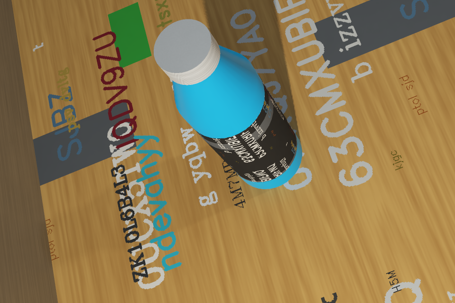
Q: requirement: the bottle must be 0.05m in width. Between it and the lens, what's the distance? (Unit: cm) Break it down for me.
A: True size ≈ 4.6 cm
Edges: (197, 132), (258, 75)
Size in the image = √((258 - 197)² + (132 - 75)²) = 83 px
Focal length ≈ 690 px
Depth = focal length × true size / size in the image = 690 × 4.6 / 83 = 38.2 cm
